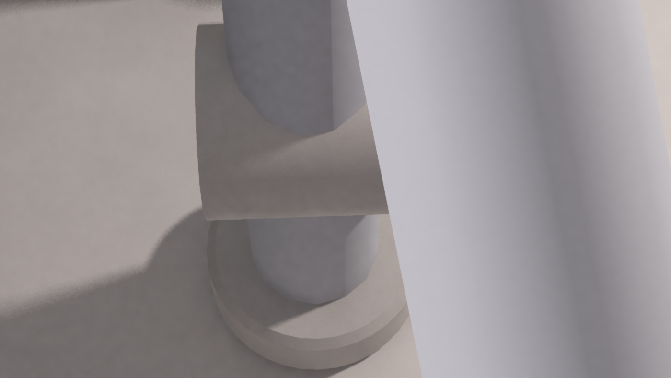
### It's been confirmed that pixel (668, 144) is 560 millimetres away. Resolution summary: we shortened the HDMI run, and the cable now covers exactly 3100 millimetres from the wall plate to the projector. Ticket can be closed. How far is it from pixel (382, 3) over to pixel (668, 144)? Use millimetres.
358 millimetres

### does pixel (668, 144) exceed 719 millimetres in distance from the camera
no

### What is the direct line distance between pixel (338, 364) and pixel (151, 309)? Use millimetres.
65 millimetres

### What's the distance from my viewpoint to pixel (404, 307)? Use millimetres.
515 millimetres

